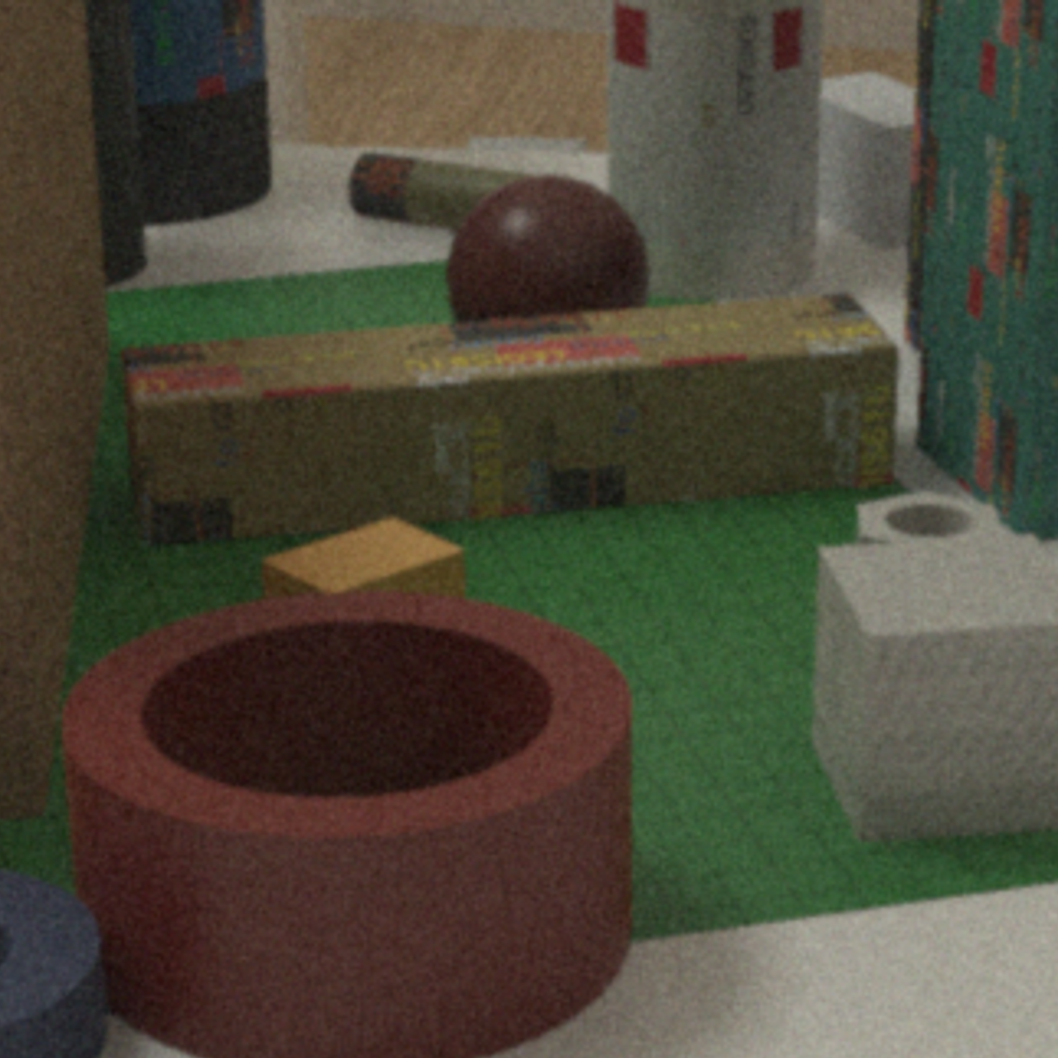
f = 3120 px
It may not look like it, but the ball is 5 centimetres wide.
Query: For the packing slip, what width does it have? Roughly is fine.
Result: 5 centimetres, as you mentioned.
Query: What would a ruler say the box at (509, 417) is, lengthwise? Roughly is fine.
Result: 19 centimetres end to end.
